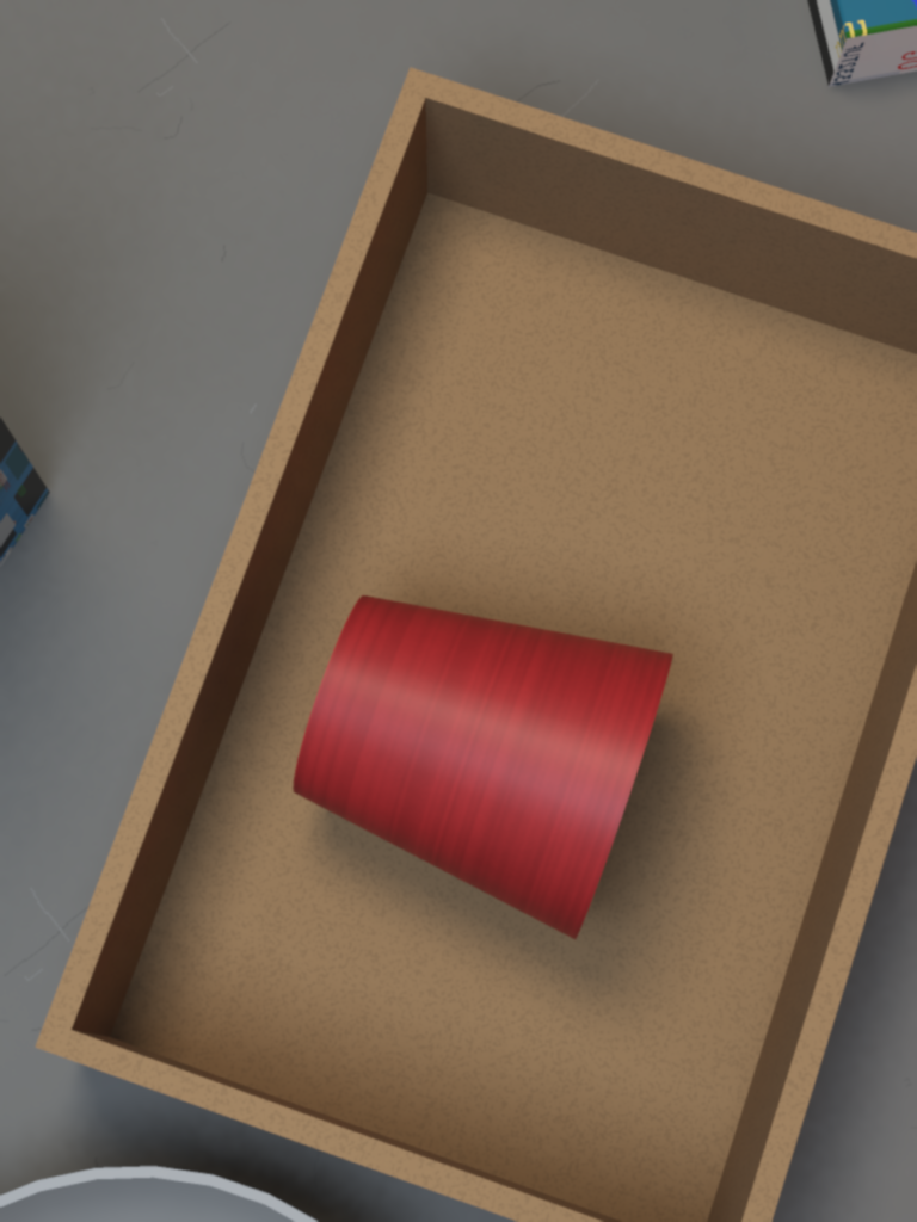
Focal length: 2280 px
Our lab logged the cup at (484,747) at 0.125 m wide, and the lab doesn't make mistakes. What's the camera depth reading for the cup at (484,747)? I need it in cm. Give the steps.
Actual span ~ 12.5 cm, as given
Edge pixels: (318, 694), (627, 797)
Apparent span = sqrt((627 - 318)**2 + (797 - 694)**2) = 326 px
Distance from the camera = focal length * actual span / apparent span = 2280 * 12.5 / 326 = 87.4 cm
